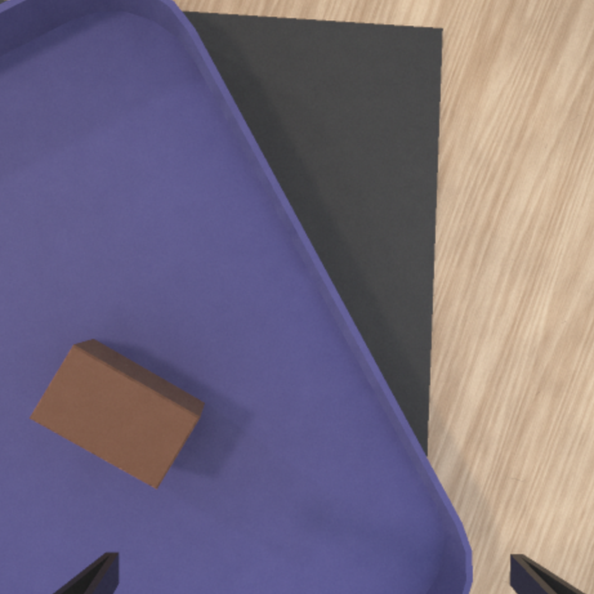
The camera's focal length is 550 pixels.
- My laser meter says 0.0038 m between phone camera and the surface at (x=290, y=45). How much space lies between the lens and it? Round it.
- I think there's been a mix-up: it looks like 0.21 m, not 0.0038 m.
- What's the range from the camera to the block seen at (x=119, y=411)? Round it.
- 0.18 m.
